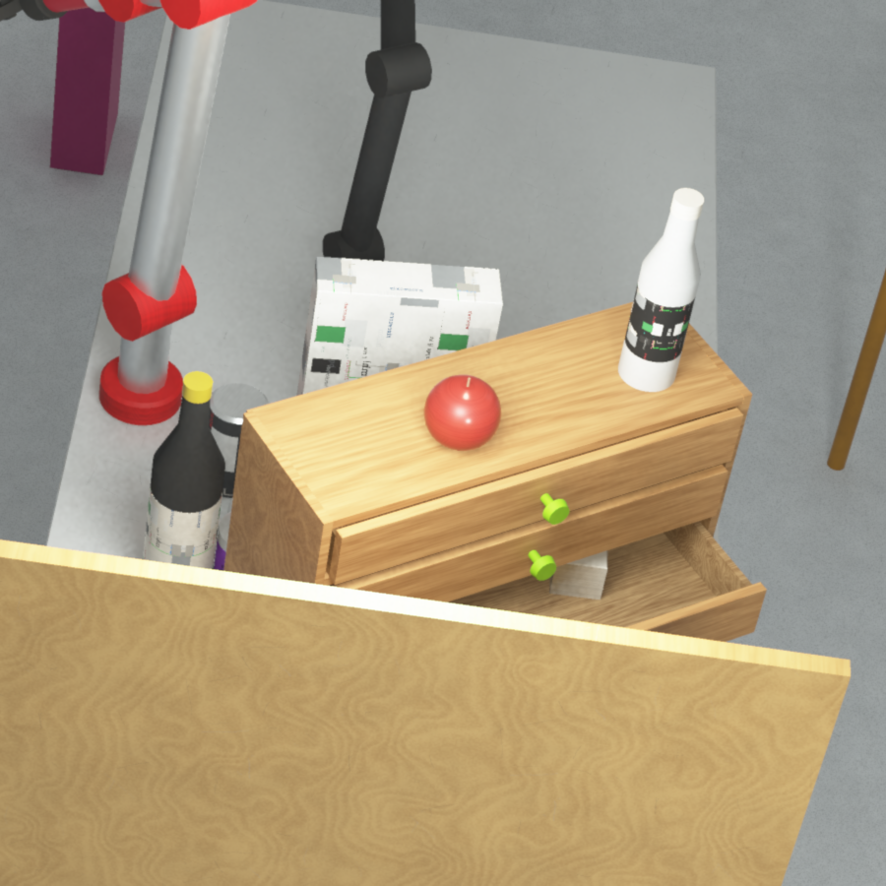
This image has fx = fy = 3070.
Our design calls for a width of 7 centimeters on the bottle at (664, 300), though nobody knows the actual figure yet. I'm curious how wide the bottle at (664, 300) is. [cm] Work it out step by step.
Distance from the camera ~ 307.7 cm
Edge pixels: (638, 282), (695, 297)
Apparent span = sqrt((695 - 638)**2 + (297 - 282)**2) = 59 px
Actual span = distance from the camera * apparent span / focal length = 307.7 * 59 / 3070 = 5.9 cm
